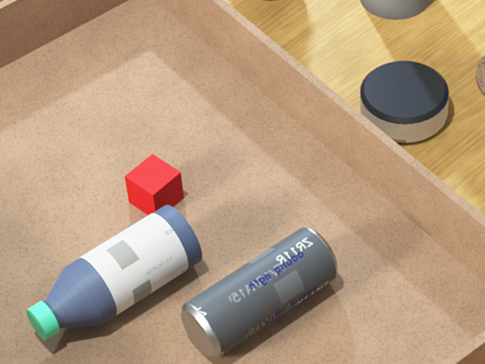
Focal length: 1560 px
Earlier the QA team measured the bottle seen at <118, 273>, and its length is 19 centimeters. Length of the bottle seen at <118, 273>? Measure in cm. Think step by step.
Actual span ~ 19.0 cm (your figure)
So the length is 19.0 cm.
